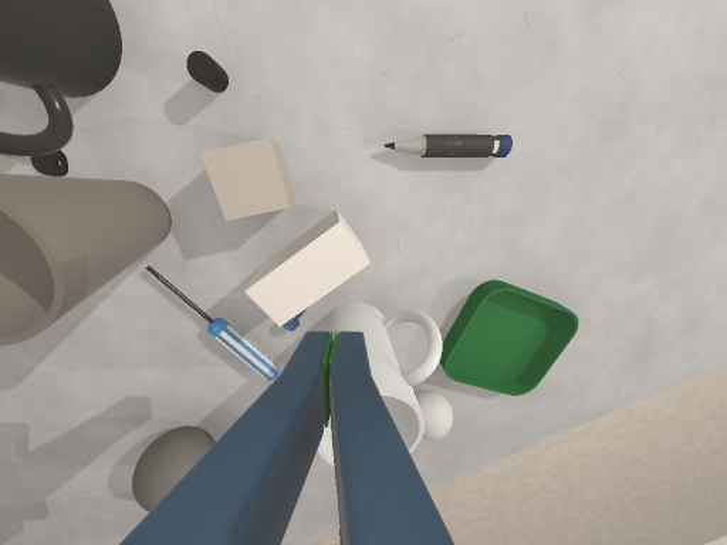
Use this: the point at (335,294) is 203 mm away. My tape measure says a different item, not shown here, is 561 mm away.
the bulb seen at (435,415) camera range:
217 mm
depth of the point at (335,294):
203 mm
